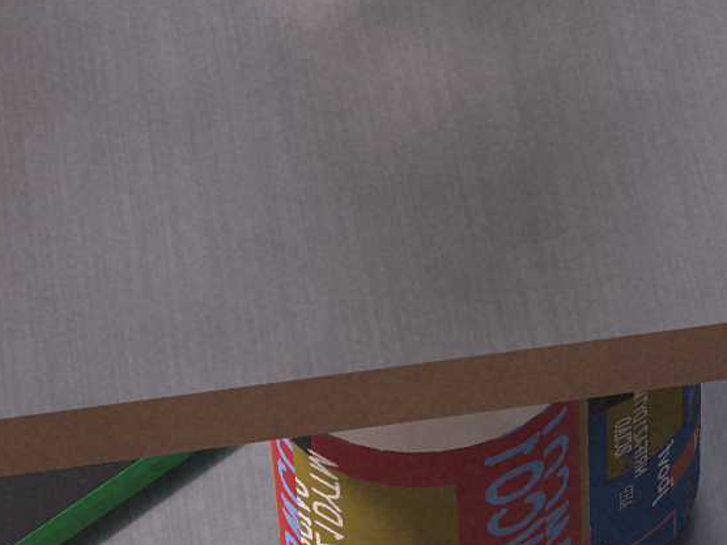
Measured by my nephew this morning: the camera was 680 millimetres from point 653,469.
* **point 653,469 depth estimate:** 680 millimetres.
